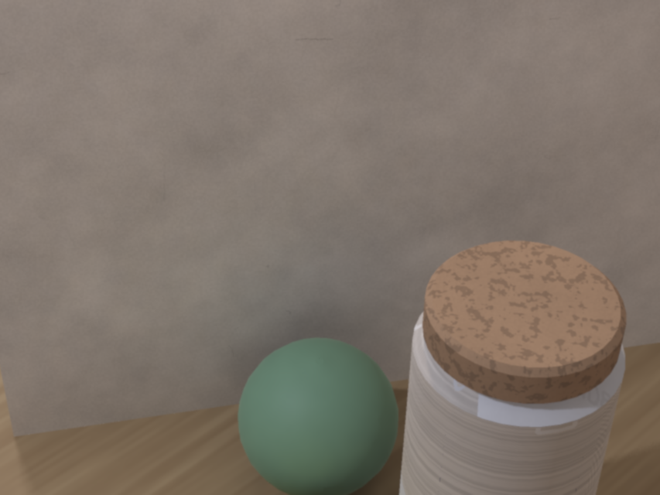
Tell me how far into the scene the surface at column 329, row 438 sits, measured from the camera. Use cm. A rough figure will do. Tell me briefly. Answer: Around 48 cm.
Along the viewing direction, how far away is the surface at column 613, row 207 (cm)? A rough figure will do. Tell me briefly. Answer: Maybe 53 cm.
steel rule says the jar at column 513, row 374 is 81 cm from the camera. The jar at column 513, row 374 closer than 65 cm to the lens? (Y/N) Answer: N
